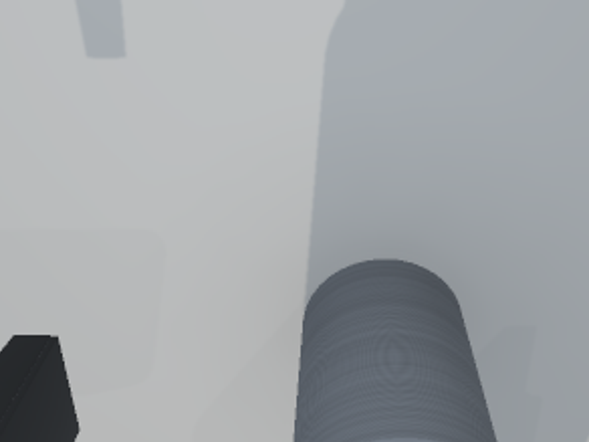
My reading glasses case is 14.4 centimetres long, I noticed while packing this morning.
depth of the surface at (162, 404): 16.5 centimetres
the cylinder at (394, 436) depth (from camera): 9.7 centimetres
